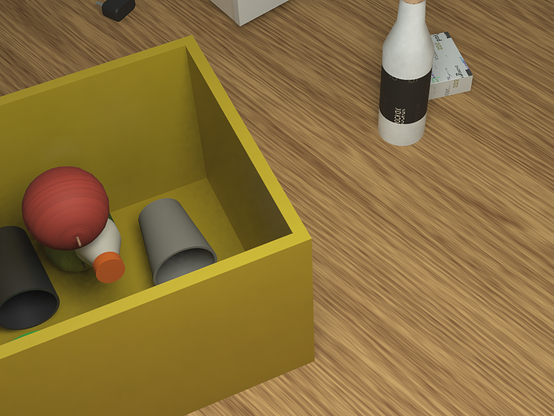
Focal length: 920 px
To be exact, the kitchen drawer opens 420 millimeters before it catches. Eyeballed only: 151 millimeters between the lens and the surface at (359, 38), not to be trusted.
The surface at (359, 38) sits 1292 millimeters from the camera.
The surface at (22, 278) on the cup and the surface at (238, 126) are 292 millimeters apart.
